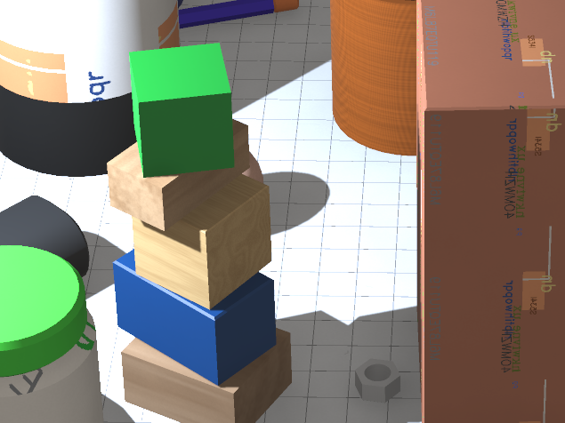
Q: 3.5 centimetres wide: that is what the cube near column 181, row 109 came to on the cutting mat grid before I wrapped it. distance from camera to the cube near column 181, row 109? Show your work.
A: Physical span ≈ 3.5 cm (as stated)
Endpoints: (134, 115), (230, 105)
Span in the image = √((230 − 134)² + (115 − 105)²) = 97 px
Focal length ≈ 2650 px
Distance from the camera = focal length × physical span / span in the image = 2650 × 3.5 / 97 = 95.6 cm
